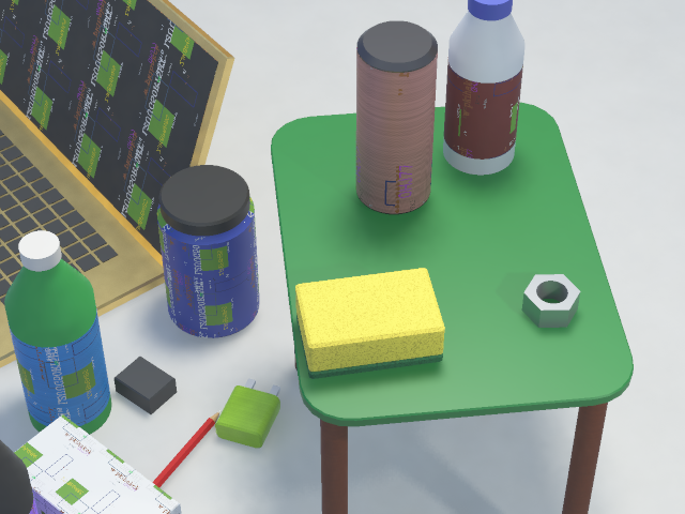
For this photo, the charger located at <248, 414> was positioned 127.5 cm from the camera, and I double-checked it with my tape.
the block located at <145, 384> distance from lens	129.9 cm
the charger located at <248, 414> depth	127.5 cm
